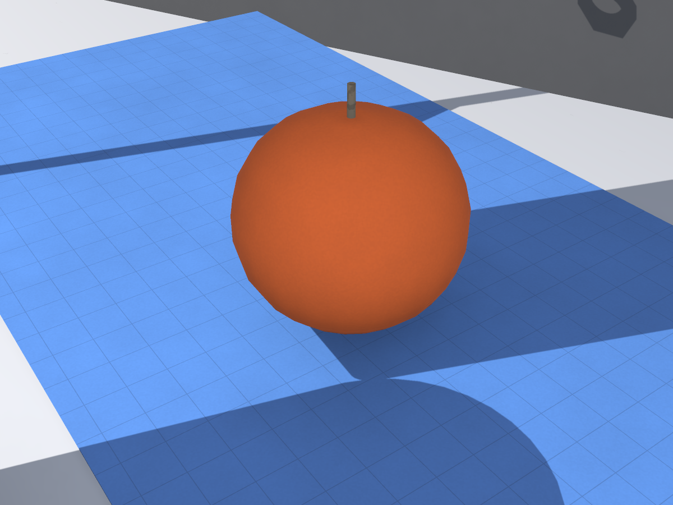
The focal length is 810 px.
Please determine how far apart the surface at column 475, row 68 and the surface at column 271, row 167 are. 53.8 centimetres.
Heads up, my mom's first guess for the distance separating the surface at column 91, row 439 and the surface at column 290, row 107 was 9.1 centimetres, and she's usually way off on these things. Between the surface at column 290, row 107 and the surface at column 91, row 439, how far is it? 22.1 centimetres.
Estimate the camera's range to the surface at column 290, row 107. 40.3 centimetres.
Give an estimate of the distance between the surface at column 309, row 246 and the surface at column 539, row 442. 8.3 centimetres.
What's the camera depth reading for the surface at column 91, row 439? 22.5 centimetres.
